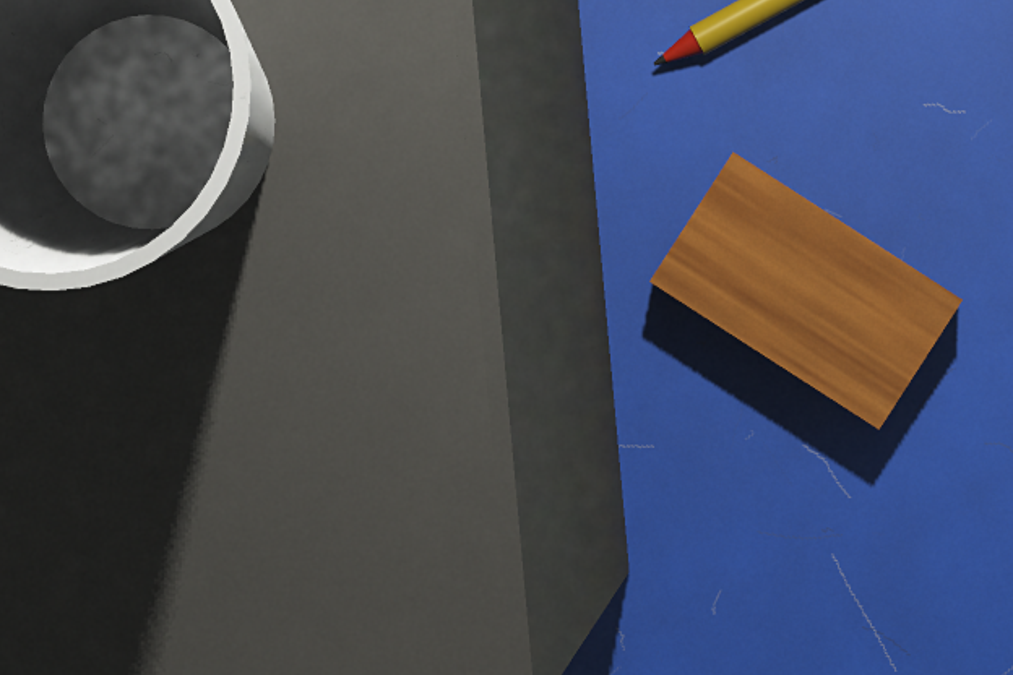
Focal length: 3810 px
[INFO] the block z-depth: 1.2 m.
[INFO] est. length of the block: 0.09 m.
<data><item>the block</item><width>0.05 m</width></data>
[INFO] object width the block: 0.05 m.
